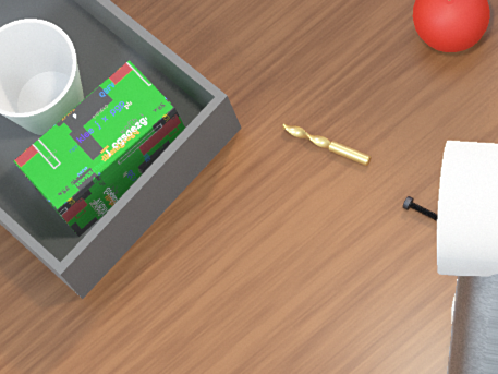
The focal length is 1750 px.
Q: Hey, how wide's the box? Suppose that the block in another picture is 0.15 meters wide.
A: 0.08 meters
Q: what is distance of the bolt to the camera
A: 1.44 meters
